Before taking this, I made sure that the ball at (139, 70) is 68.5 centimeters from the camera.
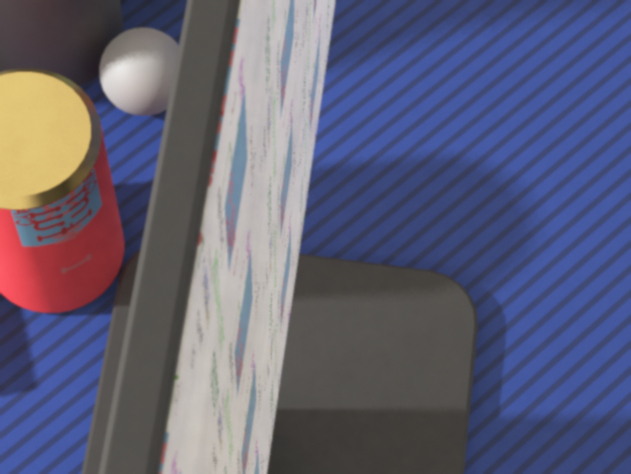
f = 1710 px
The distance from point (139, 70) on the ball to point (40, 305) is 10.2 centimeters.
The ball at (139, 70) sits 68.5 centimeters from the camera.
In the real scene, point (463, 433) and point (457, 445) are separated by 0.6 centimeters, point to point.
